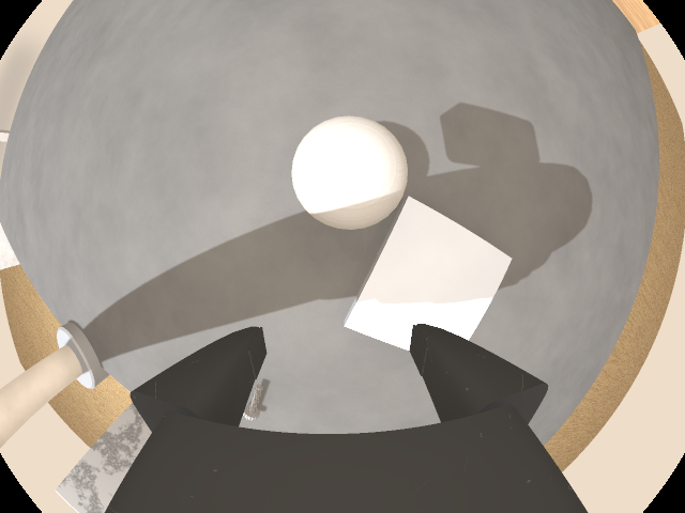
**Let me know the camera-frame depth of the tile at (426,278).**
14.7 cm.

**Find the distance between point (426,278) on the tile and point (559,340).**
18.3 cm.

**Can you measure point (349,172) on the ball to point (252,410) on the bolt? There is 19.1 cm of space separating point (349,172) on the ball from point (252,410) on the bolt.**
19.1 cm.

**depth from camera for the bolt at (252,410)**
16.4 cm.

